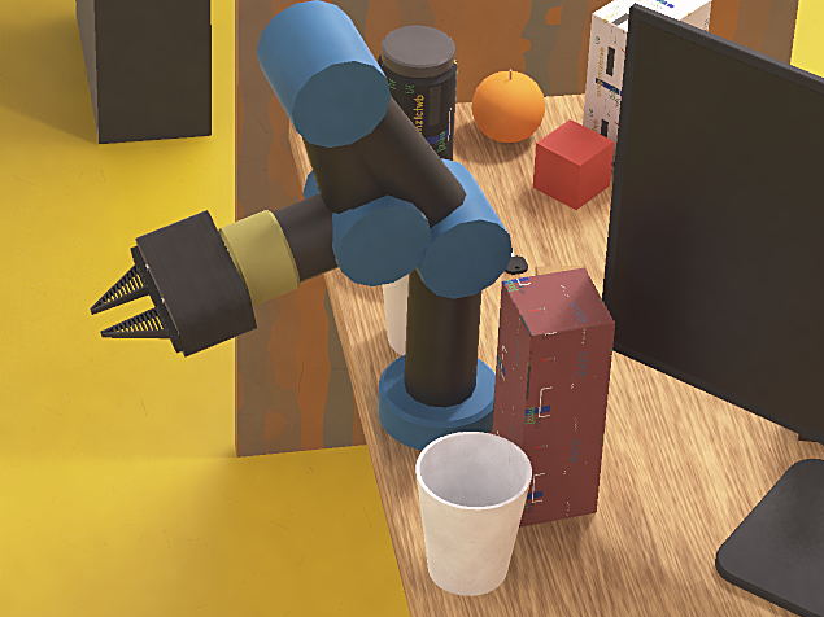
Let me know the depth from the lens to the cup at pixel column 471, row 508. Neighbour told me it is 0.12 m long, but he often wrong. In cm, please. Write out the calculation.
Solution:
Real span ~ 12.9 cm
Opposite edges: (474, 432), (474, 595)
Span in the image = 595 - 432 = 163 px
Focal length ~ 3090 px
Distance from the camera = focal length * real span / span in the image = 3090 * 12.9 / 163 = 244.5 cm
